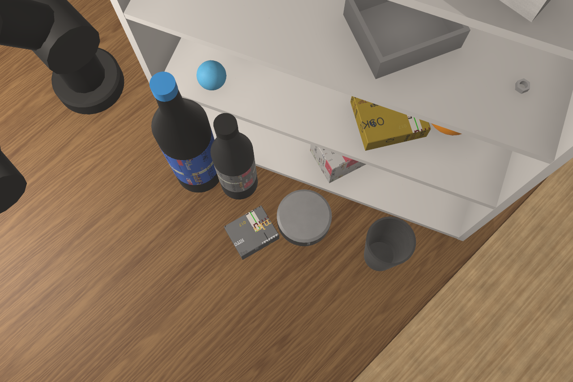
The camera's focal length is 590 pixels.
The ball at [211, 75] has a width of 3.8 centimeters.
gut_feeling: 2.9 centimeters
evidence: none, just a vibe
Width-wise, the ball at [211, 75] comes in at 3.8 centimeters.
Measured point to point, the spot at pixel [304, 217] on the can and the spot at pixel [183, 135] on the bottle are 24.5 centimeters apart.
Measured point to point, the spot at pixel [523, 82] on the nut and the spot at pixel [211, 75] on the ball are 38.1 centimeters apart.
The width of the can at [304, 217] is 8.4 centimeters.
